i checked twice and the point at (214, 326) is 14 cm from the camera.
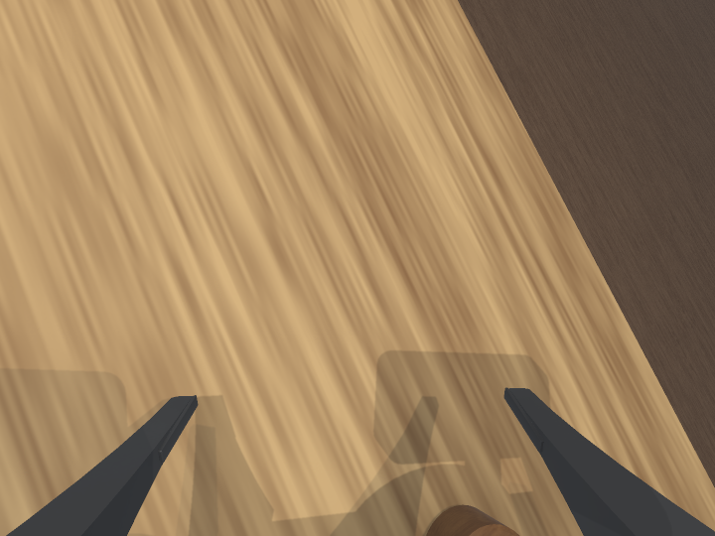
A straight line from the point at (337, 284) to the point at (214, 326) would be 5 cm long.
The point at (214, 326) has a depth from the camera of 14 cm.
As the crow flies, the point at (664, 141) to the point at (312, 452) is 223 cm.
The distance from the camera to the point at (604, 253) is 142 cm.
